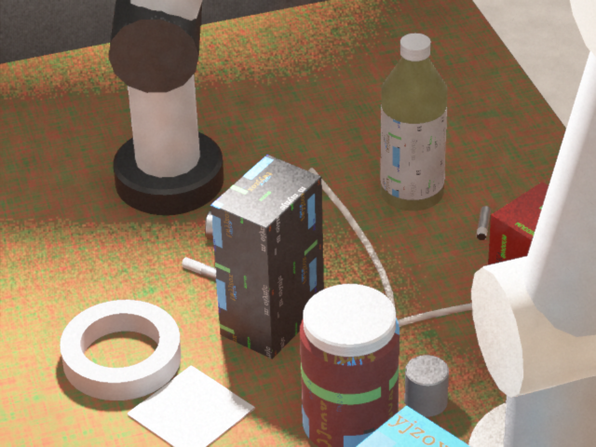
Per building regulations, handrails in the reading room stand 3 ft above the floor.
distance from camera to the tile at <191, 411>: 5 ft
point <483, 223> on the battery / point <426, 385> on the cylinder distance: 1 ft
